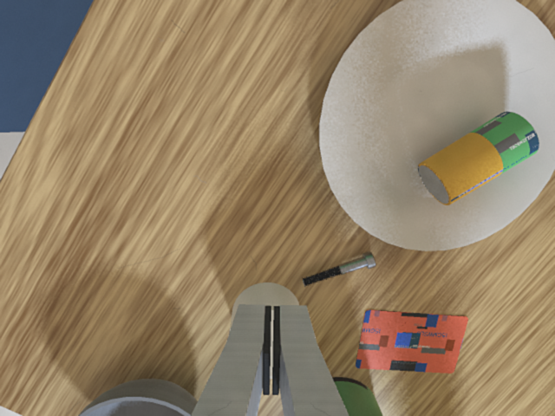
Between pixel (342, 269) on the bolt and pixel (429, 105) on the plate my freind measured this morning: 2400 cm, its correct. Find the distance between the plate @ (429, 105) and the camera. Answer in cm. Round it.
The depth is 23 cm.
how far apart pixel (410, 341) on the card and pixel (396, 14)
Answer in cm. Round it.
24 cm or so.
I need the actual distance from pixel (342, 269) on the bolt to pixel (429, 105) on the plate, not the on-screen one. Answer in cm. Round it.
About 13 cm, going by the photo. Is 2400 cm a typo?
